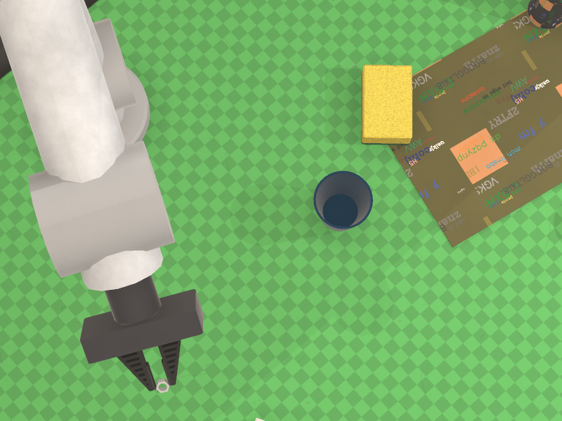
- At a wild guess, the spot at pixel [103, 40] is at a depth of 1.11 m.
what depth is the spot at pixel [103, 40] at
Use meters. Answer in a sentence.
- The spot at pixel [103, 40] sits 1.48 m from the camera.
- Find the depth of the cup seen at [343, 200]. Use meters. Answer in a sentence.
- The depth of the cup seen at [343, 200] is 1.67 m.
